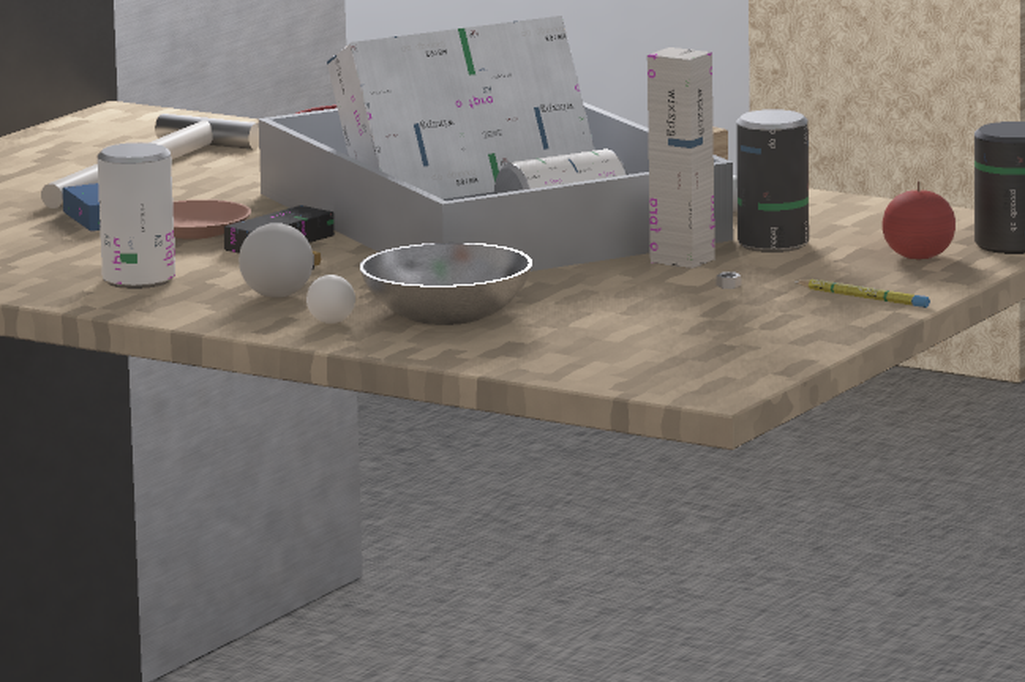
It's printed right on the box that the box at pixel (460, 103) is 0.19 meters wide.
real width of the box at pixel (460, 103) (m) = 0.19
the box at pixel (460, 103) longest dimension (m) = 0.27
